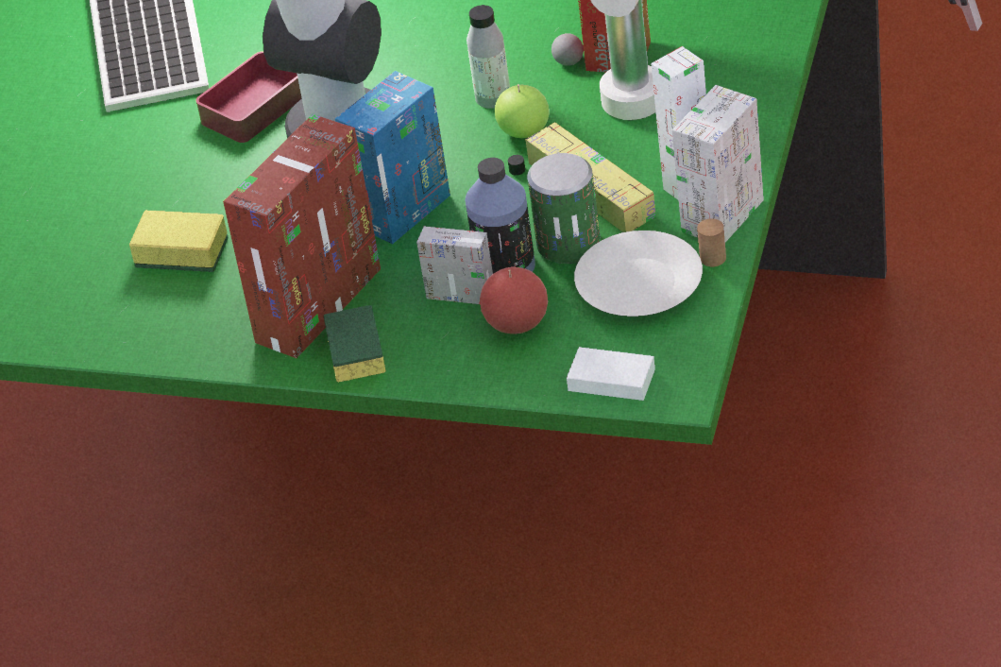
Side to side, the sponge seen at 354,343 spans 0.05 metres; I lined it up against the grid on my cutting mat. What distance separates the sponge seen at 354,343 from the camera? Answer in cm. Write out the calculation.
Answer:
Actual size ~ 5.0 cm (from the question)
Endpoints: (329, 348), (377, 338)
Size in pixels = sqrt((377 - 329)**2 + (348 - 338)**2) = 49 px
Focal length ~ 2950 px
Depth = focal length * actual size / size in pixels = 2950 * 5.0 / 49 = 301.0 cm
